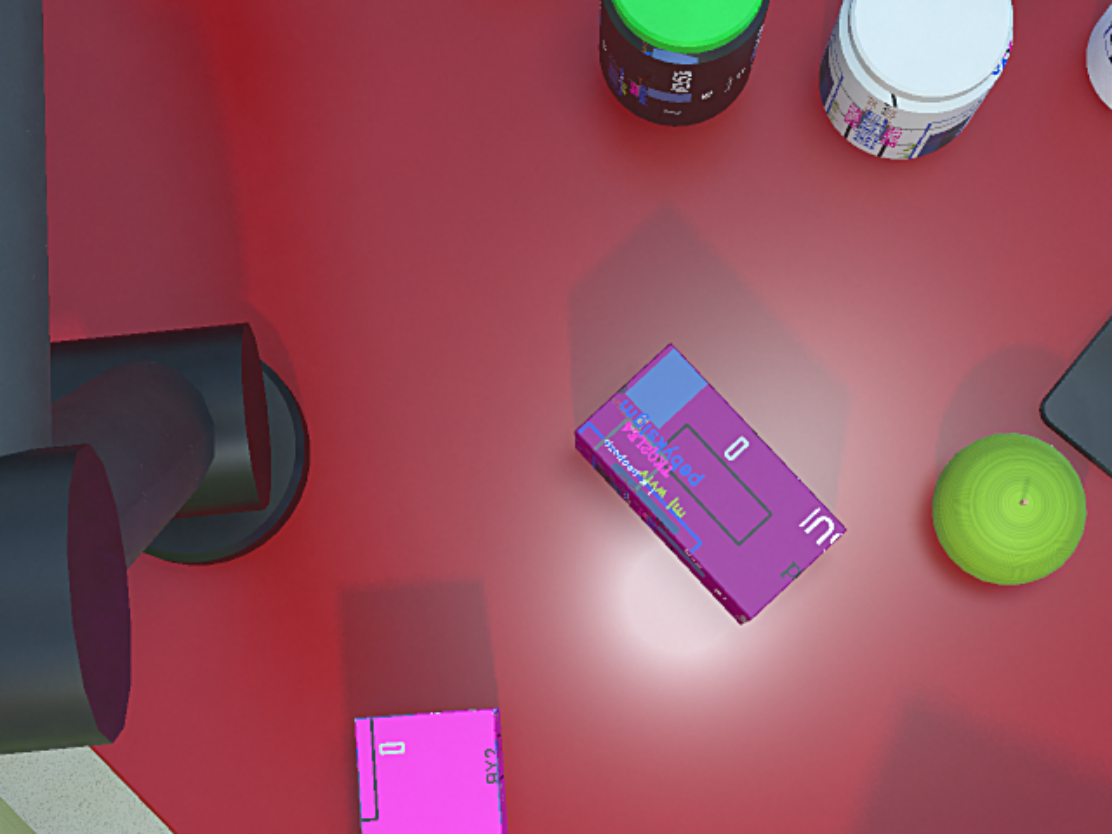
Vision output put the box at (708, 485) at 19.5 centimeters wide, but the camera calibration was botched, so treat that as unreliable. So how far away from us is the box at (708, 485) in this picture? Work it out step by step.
True span ~ 6.8 cm
Edges: (655, 532), (757, 437)
Span in the image = sqrt((757 - 655)**2 + (532 - 437)**2) = 139 px
Focal length ~ 2350 px
Depth = focal length * true span / span in the image = 2350 * 6.8 / 139 = 115.0 cm
